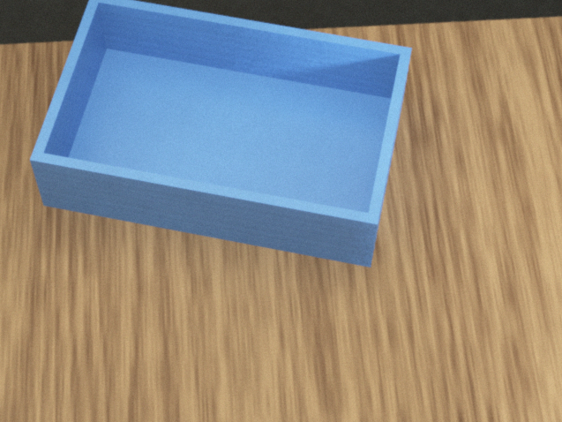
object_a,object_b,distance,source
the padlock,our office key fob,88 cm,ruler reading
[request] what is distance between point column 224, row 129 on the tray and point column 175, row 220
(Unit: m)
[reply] Around 0.045 m.
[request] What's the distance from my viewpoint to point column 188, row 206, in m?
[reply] Around 0.426 m.
